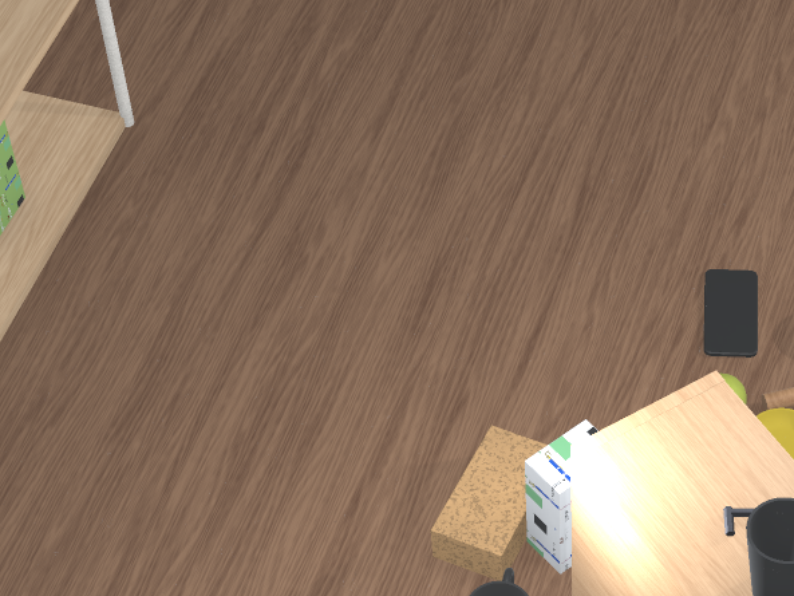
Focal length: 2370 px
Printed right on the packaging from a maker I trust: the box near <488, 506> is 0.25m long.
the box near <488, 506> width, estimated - 0.13m.
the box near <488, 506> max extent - 0.25m.
